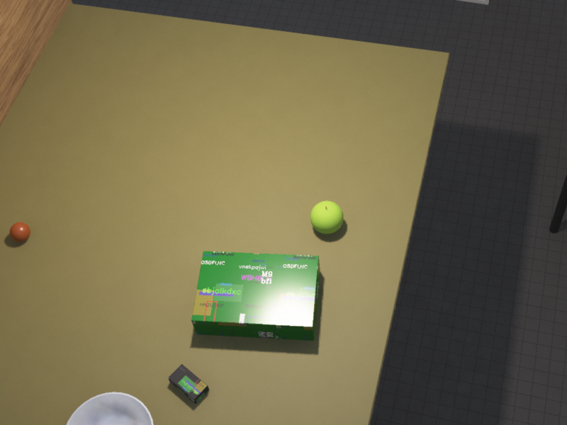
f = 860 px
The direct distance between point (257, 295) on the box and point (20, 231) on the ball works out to 54cm.
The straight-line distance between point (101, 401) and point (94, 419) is 4cm.
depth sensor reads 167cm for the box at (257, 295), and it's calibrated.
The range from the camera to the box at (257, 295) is 167cm.
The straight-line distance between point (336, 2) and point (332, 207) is 172cm.
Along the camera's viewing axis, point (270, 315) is 164cm out.
